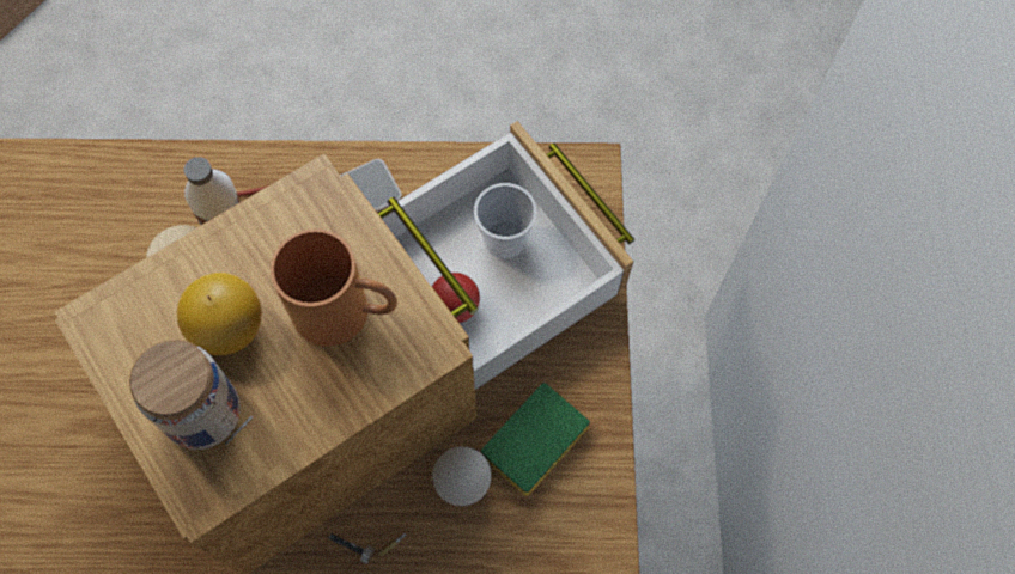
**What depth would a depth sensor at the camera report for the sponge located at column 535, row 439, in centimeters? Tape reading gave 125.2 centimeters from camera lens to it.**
125.2 centimeters

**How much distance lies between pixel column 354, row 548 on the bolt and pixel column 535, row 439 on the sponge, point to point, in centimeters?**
about 24.1 centimeters

